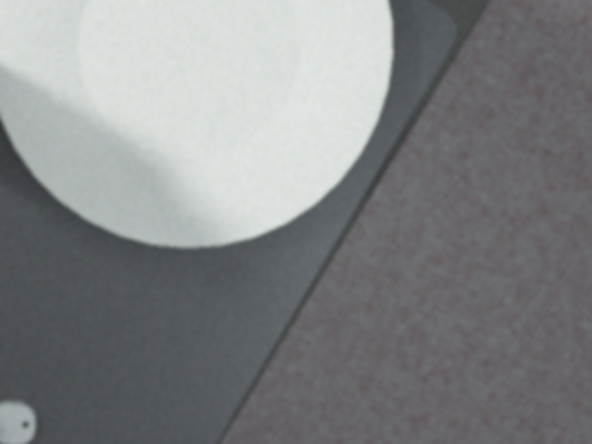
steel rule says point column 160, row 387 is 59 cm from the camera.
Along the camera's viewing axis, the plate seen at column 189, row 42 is 54 cm out.
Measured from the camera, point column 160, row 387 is 59 cm away.
